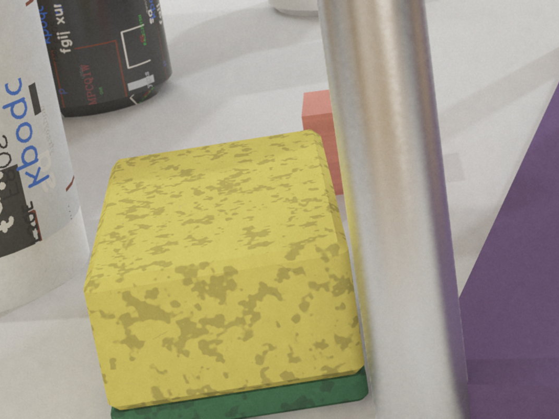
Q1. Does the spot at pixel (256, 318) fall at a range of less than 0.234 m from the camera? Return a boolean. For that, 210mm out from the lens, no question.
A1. True

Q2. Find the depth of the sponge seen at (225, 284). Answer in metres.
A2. Roughly 0.208 m

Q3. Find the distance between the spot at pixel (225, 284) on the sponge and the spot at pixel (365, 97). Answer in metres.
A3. Roughly 0.043 m

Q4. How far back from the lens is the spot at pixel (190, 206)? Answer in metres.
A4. Roughly 0.233 m

